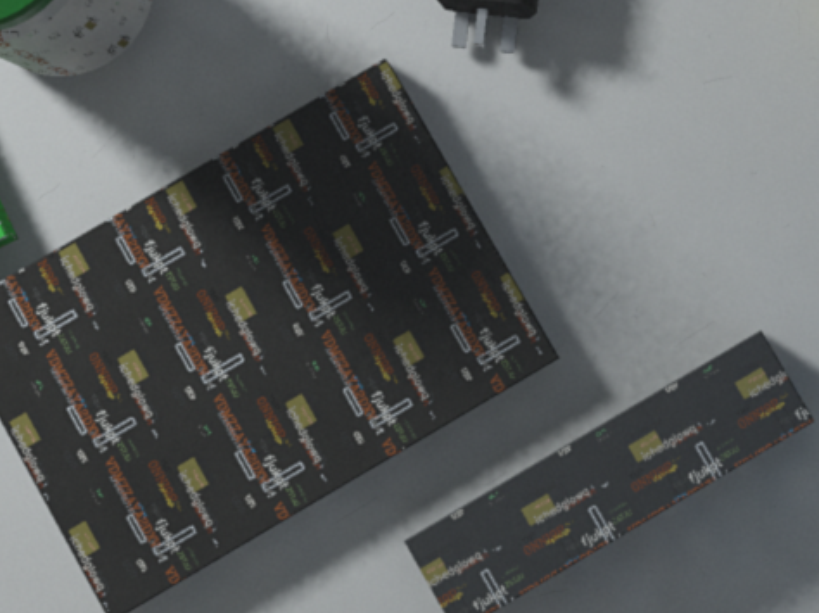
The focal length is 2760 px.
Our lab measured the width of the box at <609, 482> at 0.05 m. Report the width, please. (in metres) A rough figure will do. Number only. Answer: 0.05
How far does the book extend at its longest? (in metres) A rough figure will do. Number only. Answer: 0.25
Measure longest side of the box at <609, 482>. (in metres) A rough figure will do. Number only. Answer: 0.19
